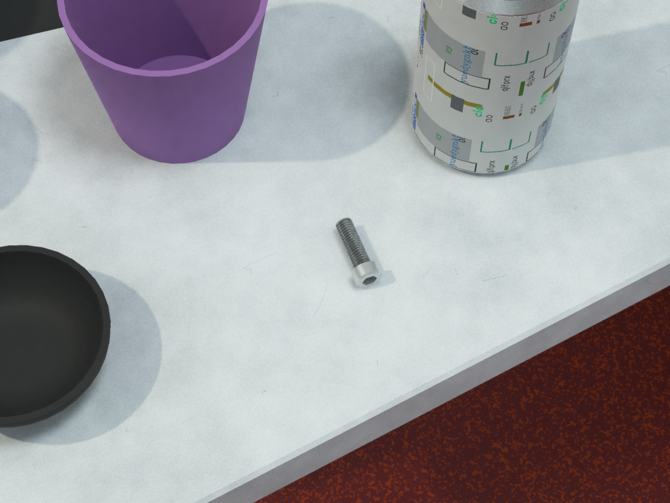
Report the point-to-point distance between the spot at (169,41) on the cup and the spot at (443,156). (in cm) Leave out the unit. 14
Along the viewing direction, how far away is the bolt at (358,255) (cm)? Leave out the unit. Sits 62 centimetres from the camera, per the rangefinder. 62
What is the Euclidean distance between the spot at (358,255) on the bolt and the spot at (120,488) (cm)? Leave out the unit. 13
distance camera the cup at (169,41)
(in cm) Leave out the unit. 67
